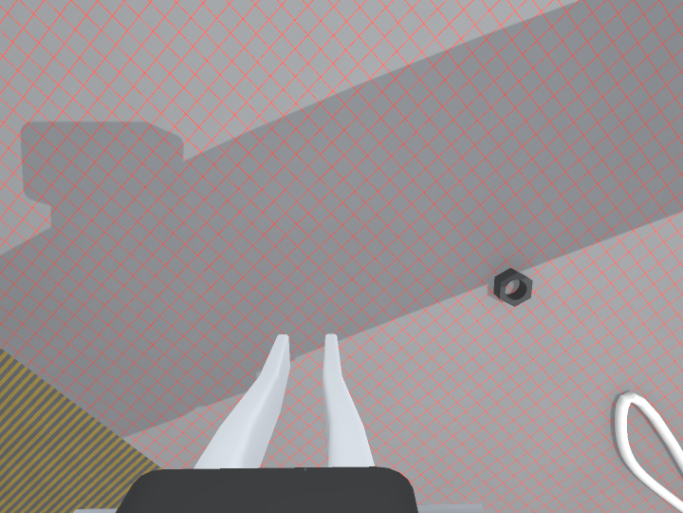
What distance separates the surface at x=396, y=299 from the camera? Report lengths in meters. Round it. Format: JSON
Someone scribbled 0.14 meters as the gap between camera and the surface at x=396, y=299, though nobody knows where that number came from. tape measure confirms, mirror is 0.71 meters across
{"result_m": 0.21}
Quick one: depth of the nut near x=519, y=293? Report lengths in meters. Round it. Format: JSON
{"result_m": 0.2}
